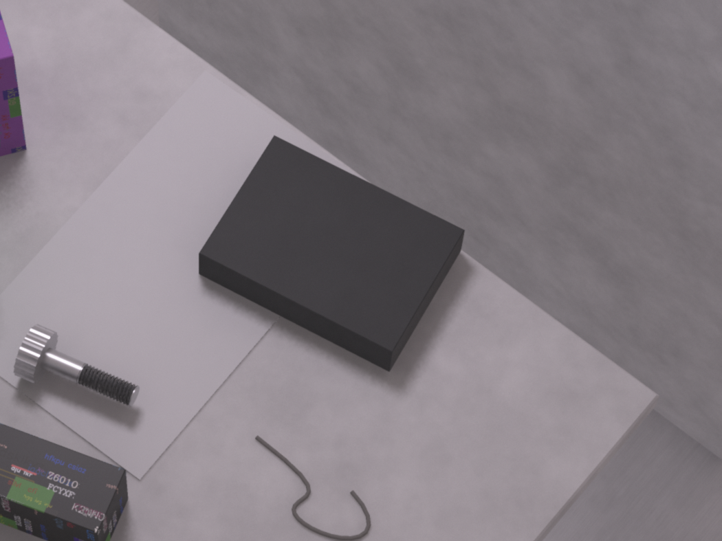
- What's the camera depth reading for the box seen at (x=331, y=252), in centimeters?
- I'd say 230 cm.
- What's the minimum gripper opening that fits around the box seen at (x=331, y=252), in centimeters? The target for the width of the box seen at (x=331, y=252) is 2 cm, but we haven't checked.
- 20 cm, roughly.
